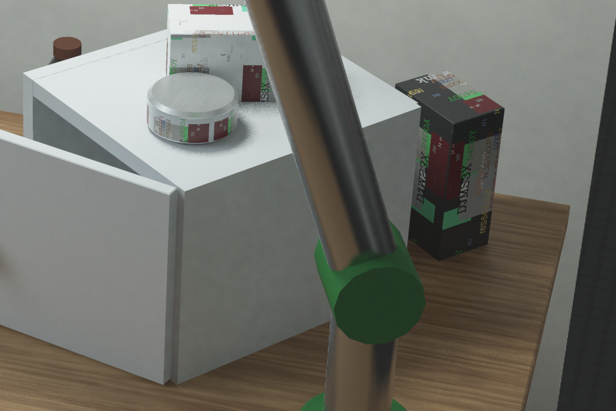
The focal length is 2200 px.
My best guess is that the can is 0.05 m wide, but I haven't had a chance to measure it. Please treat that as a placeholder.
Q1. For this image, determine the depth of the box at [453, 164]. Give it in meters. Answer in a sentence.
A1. It's roughly 2.21 m from the lens.

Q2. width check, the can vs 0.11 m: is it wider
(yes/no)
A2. no

